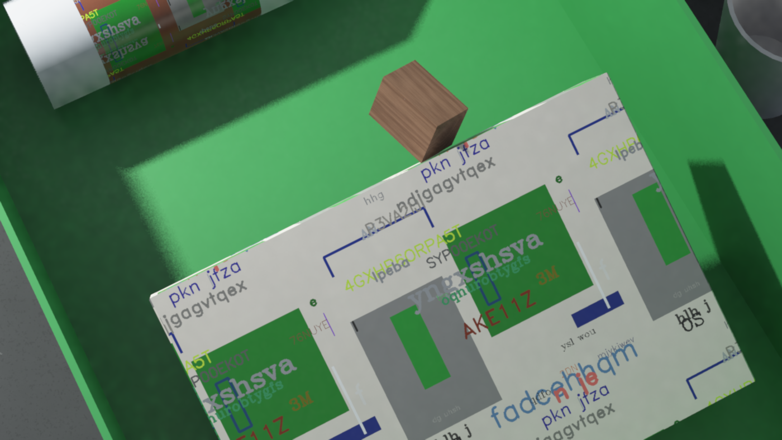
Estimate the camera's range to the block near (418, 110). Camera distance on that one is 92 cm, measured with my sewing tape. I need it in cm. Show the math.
Distance ≈ 92.0 cm, as given
Answer: 92.0 cm
